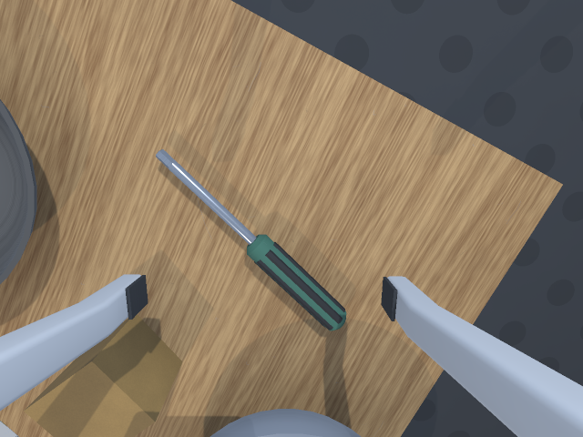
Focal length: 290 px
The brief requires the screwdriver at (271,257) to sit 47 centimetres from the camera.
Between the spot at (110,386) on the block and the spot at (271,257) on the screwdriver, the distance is 10.7 centimetres.
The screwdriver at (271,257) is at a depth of 17.3 centimetres.
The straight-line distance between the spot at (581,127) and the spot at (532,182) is 4.4 centimetres.
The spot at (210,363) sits 20.6 centimetres from the camera.
